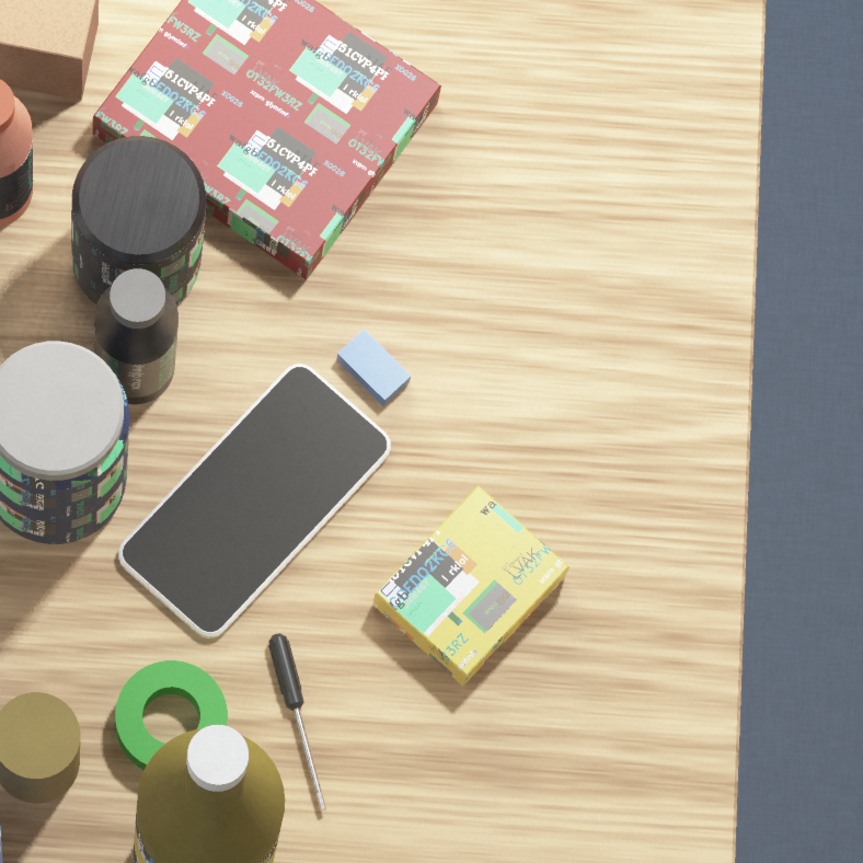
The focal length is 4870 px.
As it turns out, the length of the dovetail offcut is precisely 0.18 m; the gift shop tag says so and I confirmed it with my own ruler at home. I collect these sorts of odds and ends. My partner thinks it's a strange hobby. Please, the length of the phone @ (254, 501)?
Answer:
0.16 m
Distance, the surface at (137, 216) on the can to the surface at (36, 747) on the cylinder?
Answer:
0.3 m
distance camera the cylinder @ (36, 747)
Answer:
2.63 m
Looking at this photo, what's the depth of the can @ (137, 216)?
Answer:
2.67 m
